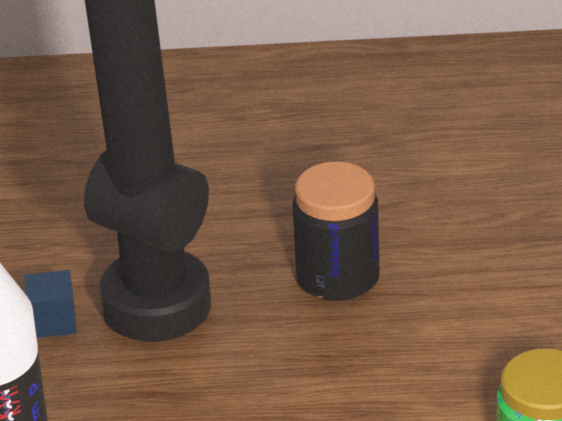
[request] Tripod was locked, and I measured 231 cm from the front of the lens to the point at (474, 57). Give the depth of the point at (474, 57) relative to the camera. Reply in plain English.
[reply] According to the information above, 231 cm.
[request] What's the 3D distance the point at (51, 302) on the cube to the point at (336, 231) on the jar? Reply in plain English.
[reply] I get 24 cm.
